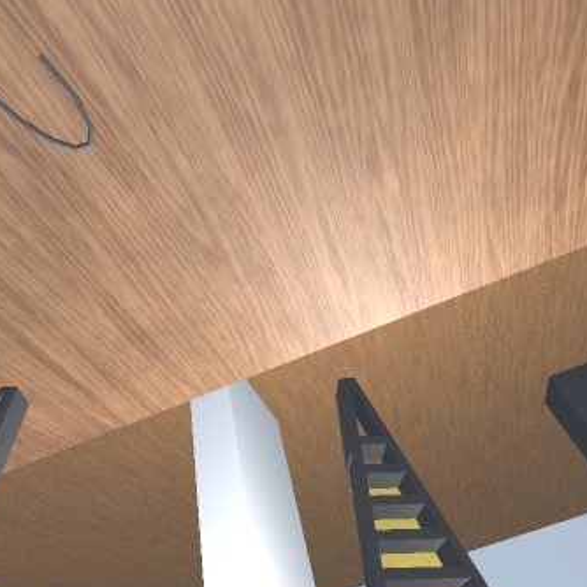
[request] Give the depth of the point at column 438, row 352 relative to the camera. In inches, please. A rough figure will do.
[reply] Close to 68 inches.
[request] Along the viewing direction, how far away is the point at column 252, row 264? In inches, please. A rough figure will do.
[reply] Close to 15 inches.
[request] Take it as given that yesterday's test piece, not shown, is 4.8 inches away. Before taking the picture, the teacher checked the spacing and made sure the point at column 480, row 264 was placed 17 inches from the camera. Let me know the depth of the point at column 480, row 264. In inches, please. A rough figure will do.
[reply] The depth is 17 inches.
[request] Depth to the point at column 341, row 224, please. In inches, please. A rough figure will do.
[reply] 14 inches from the camera.
